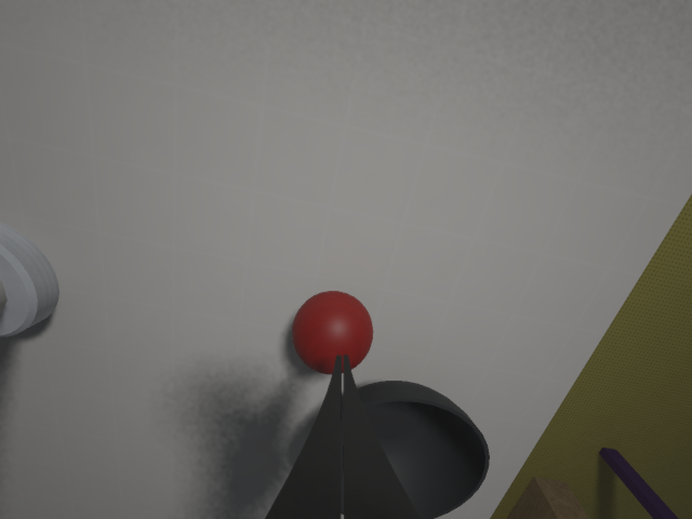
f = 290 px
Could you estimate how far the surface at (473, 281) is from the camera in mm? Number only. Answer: 221
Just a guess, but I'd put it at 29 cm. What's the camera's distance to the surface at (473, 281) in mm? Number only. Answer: 221
